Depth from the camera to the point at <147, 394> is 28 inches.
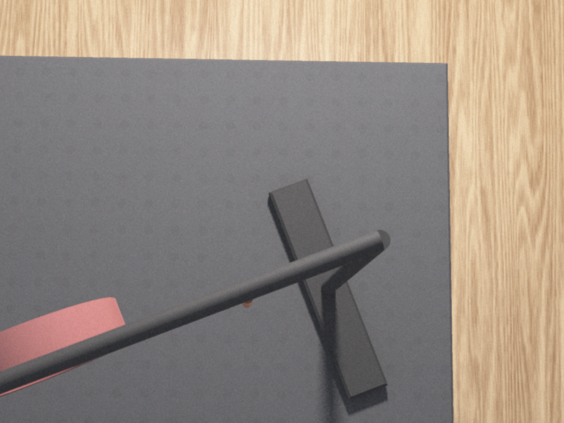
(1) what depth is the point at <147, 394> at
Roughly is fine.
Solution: 28 inches
